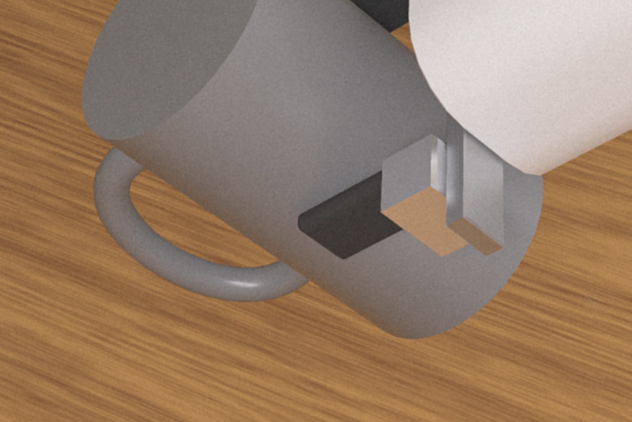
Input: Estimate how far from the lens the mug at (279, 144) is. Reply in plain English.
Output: The mug at (279, 144) is at a depth of 18.8 inches.
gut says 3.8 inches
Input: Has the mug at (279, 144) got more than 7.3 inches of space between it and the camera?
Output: yep
